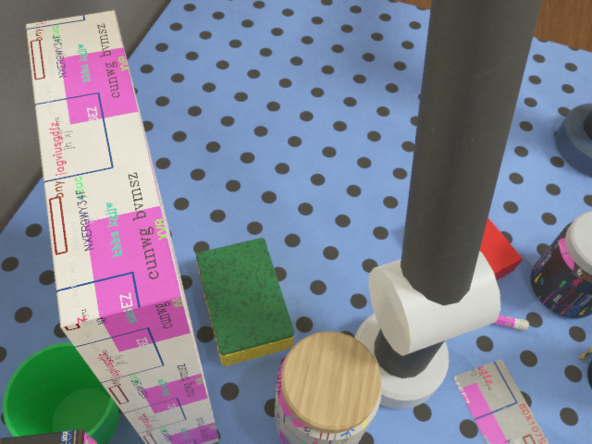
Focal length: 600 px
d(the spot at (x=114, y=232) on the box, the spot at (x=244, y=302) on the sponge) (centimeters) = 28
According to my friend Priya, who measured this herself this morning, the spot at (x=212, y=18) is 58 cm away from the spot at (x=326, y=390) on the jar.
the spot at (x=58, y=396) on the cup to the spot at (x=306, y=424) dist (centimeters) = 24
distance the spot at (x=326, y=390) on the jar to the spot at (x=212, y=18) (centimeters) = 58
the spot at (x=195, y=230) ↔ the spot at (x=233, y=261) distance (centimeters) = 8
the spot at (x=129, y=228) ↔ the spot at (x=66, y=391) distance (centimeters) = 31
